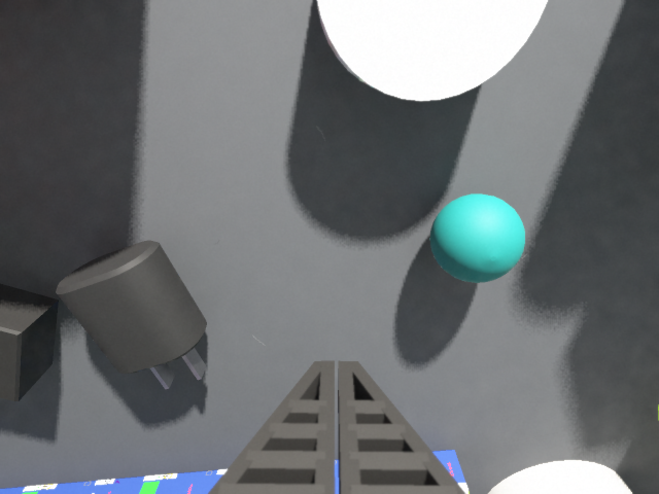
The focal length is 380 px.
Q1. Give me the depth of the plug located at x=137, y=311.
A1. about 11.1 centimetres

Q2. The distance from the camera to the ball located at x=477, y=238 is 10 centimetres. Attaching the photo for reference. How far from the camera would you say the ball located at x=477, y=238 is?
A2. 10 centimetres

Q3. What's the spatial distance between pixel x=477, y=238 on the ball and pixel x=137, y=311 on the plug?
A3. about 9.7 centimetres

